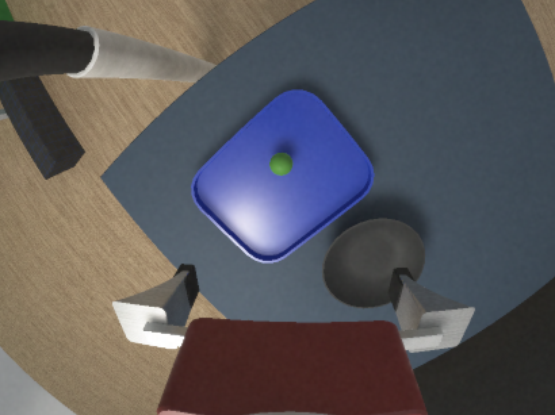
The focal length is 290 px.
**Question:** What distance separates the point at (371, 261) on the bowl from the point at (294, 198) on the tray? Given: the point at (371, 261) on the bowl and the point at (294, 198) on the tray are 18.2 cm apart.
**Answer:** 18.2 cm

